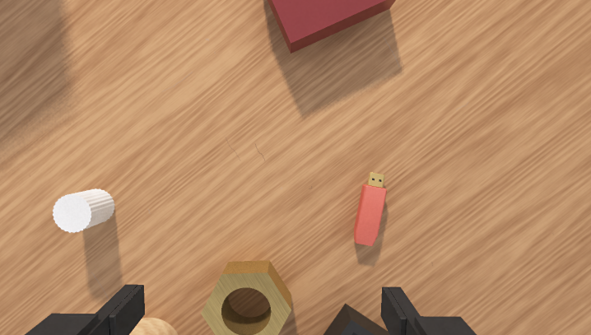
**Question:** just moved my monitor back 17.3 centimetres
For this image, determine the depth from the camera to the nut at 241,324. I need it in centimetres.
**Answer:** About 19.4 cm

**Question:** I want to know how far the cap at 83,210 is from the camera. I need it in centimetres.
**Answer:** About 17.6 cm

